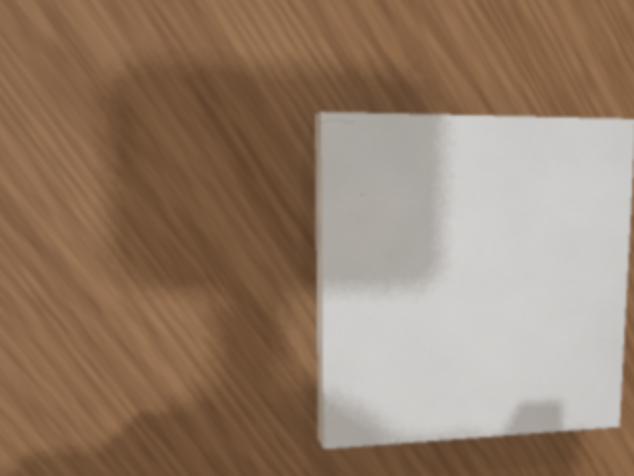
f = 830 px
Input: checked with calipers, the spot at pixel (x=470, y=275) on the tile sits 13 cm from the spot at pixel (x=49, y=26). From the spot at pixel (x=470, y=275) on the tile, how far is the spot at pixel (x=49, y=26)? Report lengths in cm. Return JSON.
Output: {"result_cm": 13}
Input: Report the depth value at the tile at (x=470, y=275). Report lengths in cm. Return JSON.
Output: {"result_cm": 24}
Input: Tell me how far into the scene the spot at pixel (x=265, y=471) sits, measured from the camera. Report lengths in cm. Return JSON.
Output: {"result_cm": 24}
